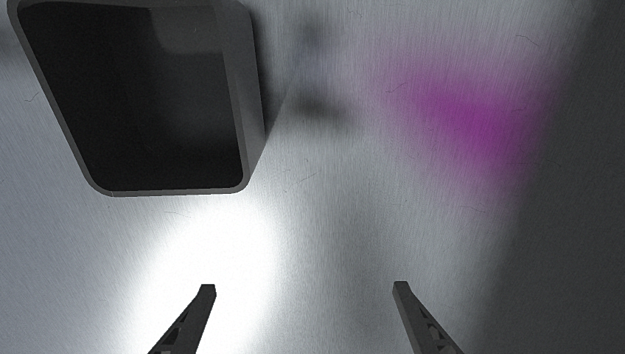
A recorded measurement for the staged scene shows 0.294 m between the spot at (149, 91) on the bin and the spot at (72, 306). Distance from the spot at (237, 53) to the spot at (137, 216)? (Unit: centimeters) Straight line: 19.8 cm.
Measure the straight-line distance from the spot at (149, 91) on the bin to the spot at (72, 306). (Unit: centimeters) I get 29.4 cm.
